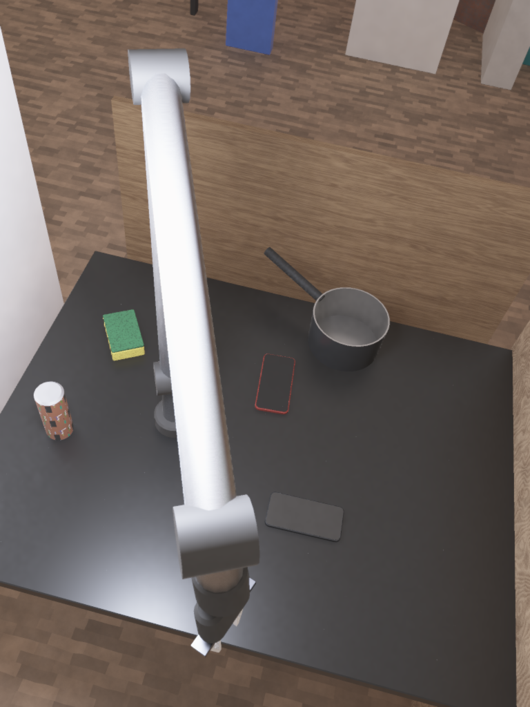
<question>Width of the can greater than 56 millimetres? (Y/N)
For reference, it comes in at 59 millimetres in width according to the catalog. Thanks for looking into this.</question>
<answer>Y</answer>
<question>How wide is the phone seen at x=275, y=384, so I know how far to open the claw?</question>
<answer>82 millimetres</answer>
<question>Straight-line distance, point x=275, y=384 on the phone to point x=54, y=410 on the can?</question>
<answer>542 millimetres</answer>
